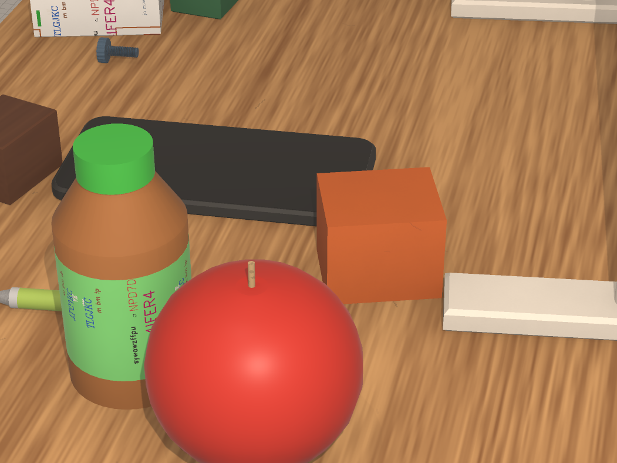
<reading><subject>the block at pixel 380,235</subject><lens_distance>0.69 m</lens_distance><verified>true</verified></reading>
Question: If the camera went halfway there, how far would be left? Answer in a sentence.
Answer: That comes to 0.345 m.

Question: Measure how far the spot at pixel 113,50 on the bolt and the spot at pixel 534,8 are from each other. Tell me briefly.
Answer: Straight line: 0.28 m.

